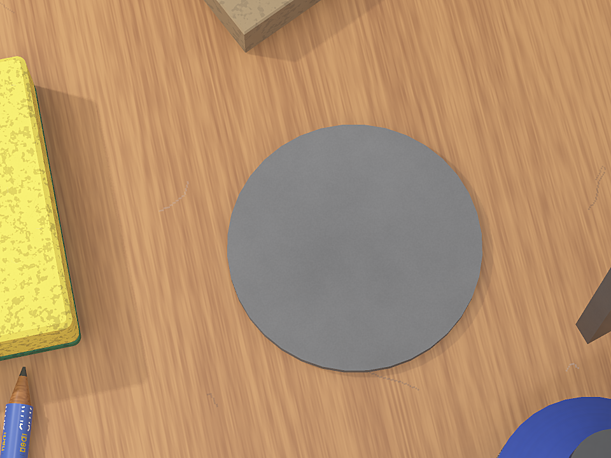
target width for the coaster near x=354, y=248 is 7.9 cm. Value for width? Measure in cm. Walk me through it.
Depth ≈ 75.9 cm
Edges: (227, 248), (482, 248)
Apparent span = 482 − 227 = 255 px
Focal length ≈ 1910 px
Actual span = depth × apparent span ÷ focal length = 75.9 × 255 ÷ 1910 = 10.1 cm
